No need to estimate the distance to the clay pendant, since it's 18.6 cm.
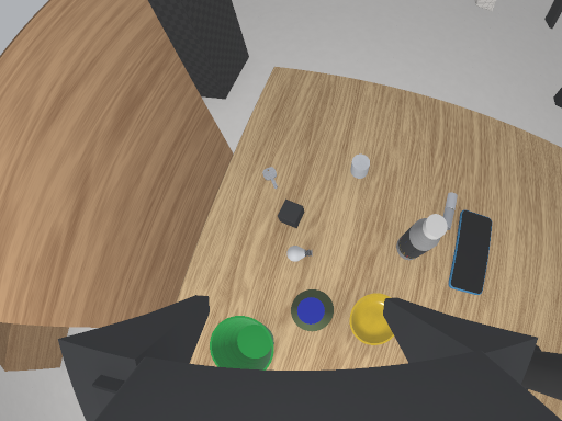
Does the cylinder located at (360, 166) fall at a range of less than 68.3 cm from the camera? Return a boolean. true
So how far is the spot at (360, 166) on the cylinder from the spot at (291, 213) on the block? 14 cm
